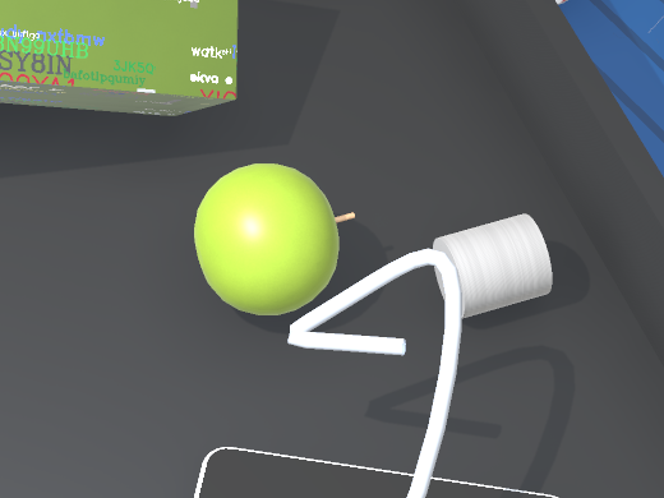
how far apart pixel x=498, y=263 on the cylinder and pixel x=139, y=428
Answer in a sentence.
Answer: Measured point to point, pixel x=498, y=263 on the cylinder and pixel x=139, y=428 are 168 mm apart.
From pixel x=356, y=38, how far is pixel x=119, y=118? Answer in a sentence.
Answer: Taking depth into account, pixel x=356, y=38 and pixel x=119, y=118 are 123 mm apart.
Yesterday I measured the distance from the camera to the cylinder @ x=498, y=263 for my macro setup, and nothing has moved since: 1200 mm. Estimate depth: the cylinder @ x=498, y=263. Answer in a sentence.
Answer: Measured from the camera, the cylinder @ x=498, y=263 is 1200 mm away.
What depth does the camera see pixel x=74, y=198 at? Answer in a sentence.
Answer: Relative to the camera, pixel x=74, y=198 sits at a depth of 1268 mm.
